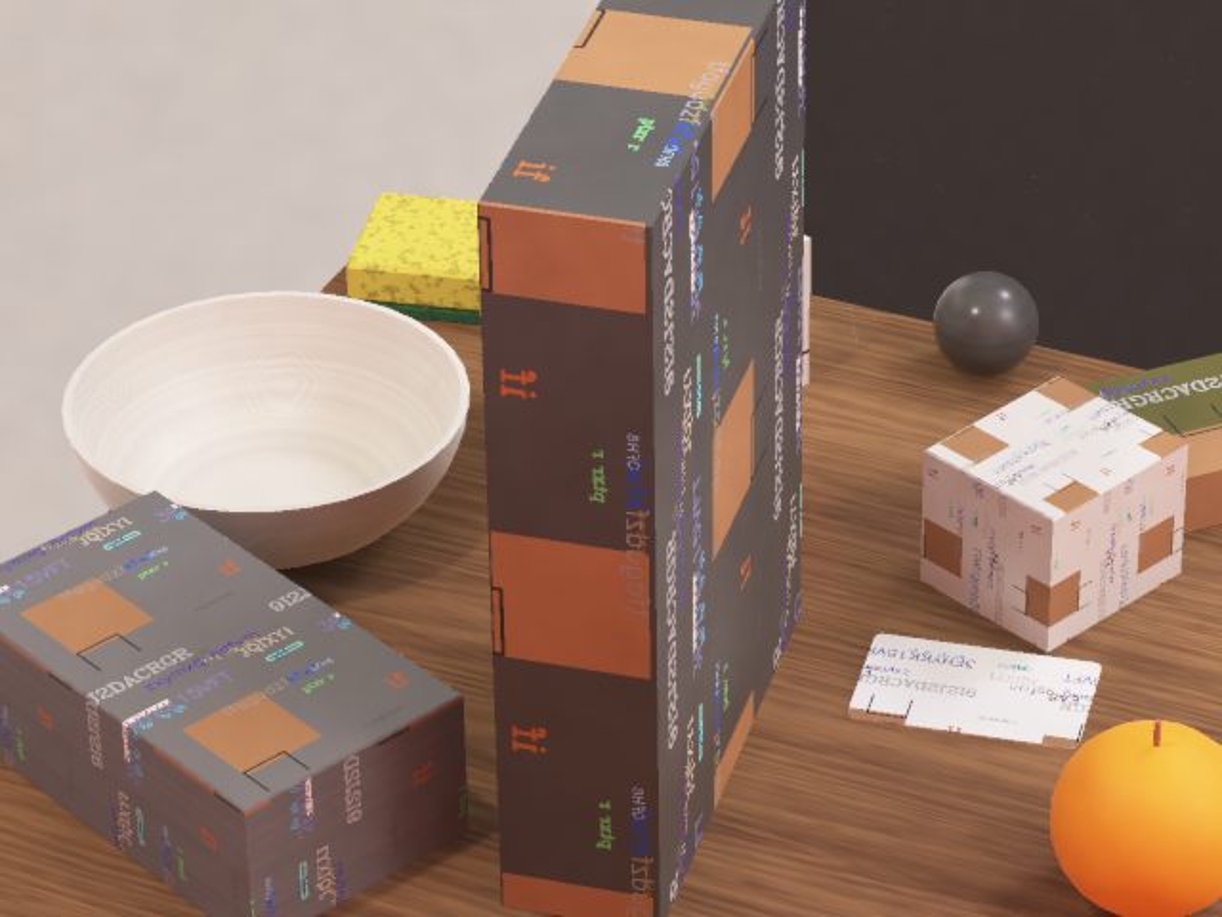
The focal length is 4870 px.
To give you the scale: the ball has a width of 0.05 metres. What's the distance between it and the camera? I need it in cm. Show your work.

True size = 5.0 cm (as stated)
Endpoints: (934, 323), (1037, 323)
Apparent size = 1037 - 934 = 103 px
Distance = focal length * true size / apparent size = 4870 * 5.0 / 103 = 236.4 cm
